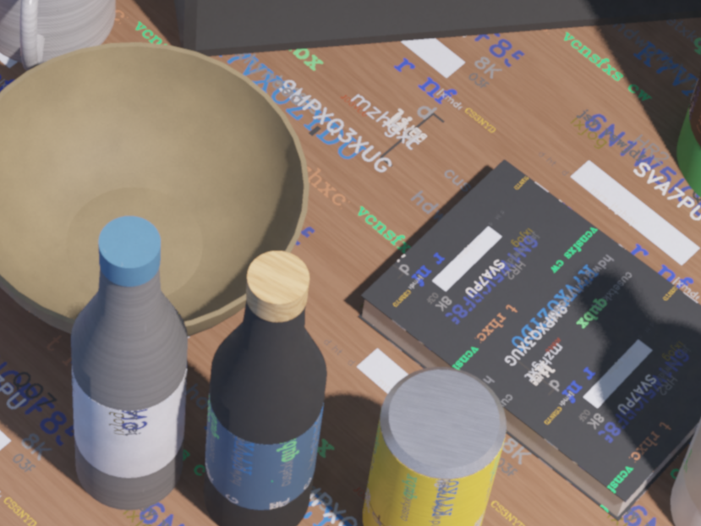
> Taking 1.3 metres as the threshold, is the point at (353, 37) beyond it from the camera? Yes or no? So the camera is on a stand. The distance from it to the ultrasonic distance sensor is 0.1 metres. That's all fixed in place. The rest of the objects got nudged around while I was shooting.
Yes.
